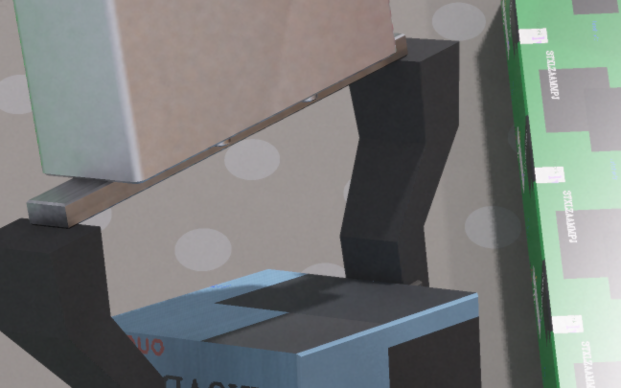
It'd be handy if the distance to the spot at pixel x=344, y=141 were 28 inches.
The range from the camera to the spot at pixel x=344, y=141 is 44 inches.
